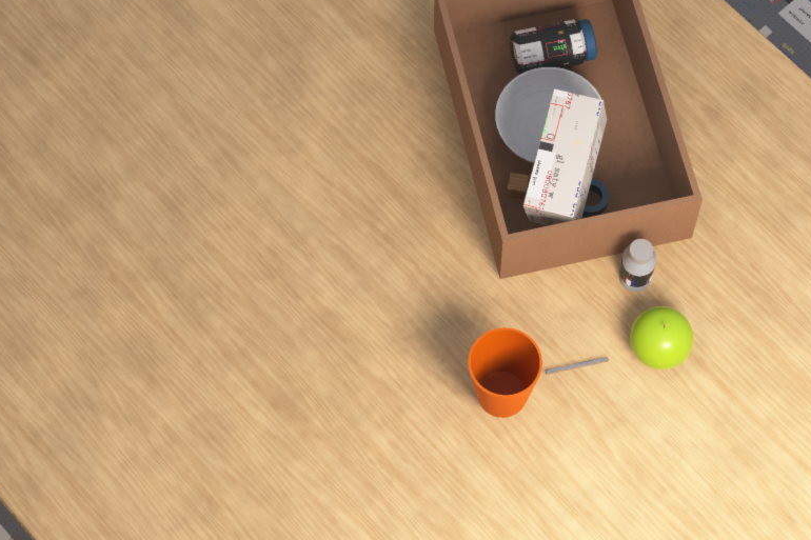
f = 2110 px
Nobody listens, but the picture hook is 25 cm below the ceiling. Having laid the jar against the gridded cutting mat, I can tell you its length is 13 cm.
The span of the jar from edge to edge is 7 cm.
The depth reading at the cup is 309 cm.
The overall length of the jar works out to 13 cm.
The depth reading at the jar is 326 cm.
